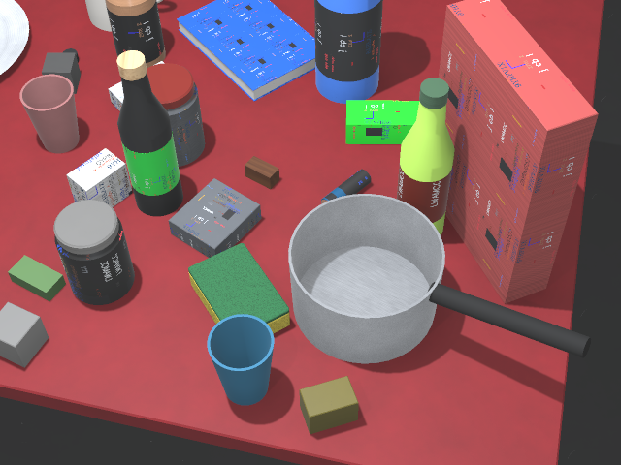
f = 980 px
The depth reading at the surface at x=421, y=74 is 137.8 cm.
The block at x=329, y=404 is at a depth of 101 cm.
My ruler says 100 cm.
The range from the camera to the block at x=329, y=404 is 100 cm.
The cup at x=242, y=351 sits 104.8 cm from the camera.
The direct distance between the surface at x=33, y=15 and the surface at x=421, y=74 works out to 58.3 cm.
